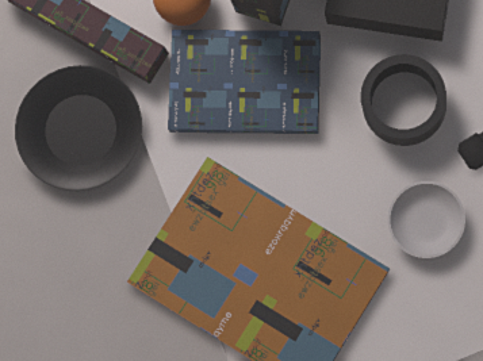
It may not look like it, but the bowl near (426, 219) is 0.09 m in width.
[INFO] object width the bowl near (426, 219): 0.09 m
